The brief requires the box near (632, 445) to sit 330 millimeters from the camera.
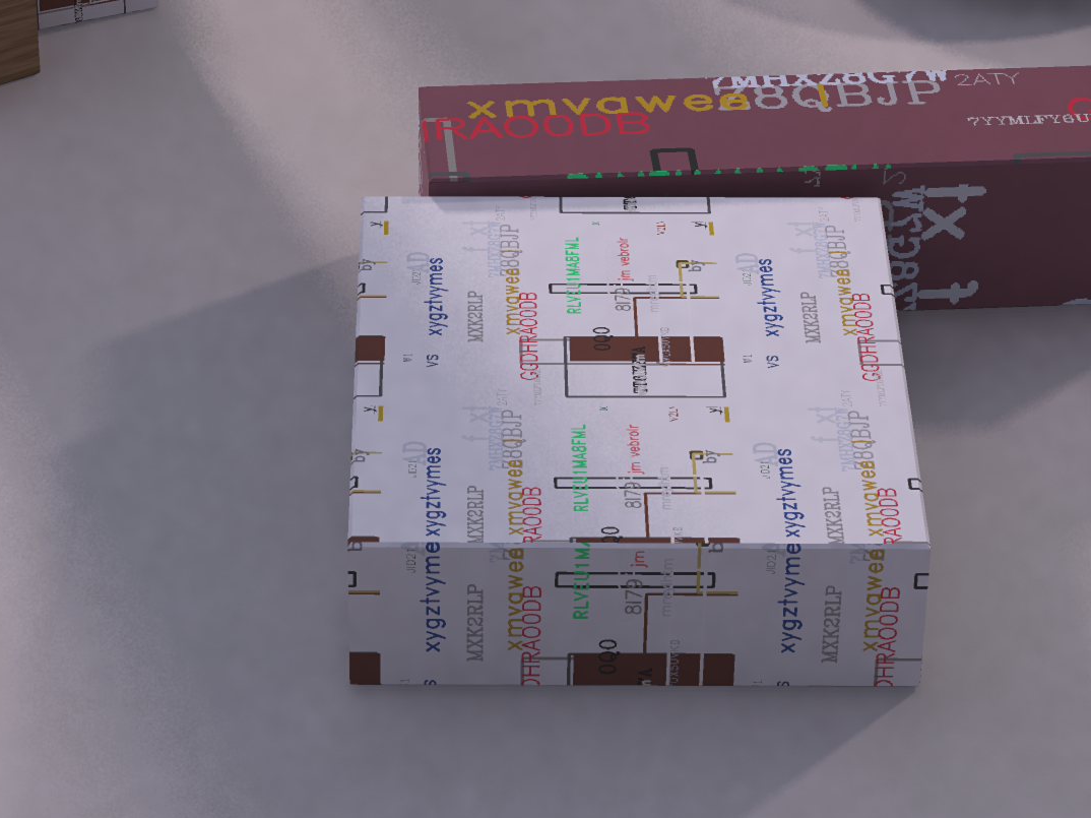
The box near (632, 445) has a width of 126 millimeters.
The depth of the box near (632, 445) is 971 millimeters.
